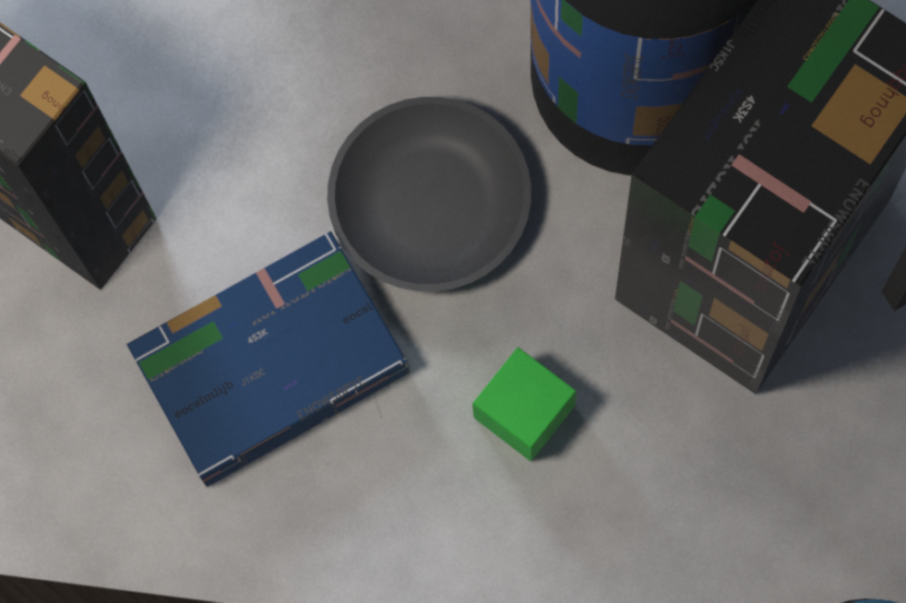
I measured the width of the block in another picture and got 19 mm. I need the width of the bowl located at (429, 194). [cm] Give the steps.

Distance from the camera ≈ 96.0 cm
Endpoints: (327, 194), (530, 194)
Span in the image = 530 − 327 = 203 px
Focal length ≈ 2450 px
Physical span = distance from the camera × span in the image / focal length = 96.0 × 203 / 2450 = 8.0 cm
